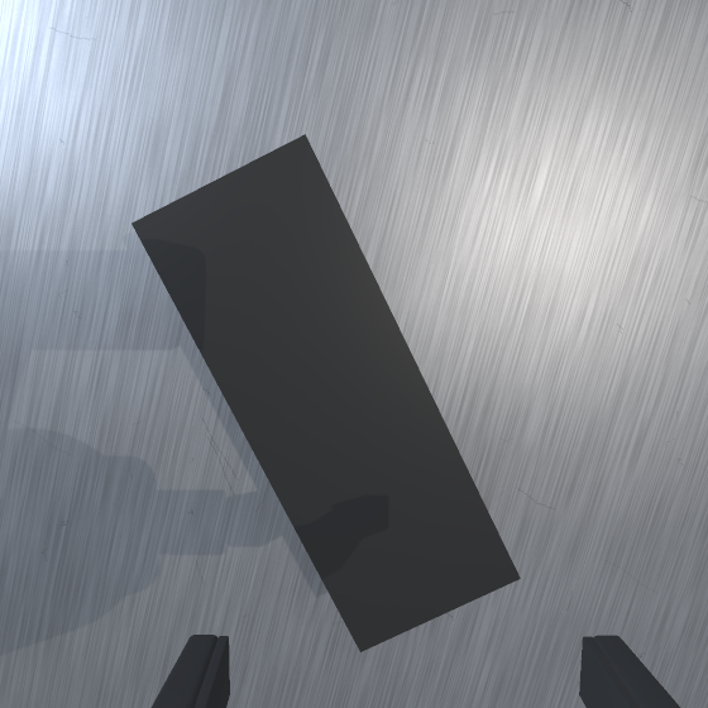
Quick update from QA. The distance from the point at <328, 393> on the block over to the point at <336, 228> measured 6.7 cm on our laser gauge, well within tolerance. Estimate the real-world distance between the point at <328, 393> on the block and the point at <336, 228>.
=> 6.7 cm
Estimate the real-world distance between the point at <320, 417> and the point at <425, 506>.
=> 5.8 cm
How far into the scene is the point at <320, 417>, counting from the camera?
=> 26.8 cm
